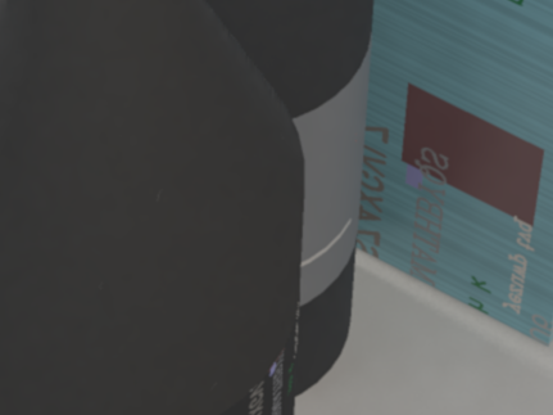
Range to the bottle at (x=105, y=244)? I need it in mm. 560
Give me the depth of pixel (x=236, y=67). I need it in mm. 569
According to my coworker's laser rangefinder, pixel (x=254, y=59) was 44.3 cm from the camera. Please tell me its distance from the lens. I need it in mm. 443
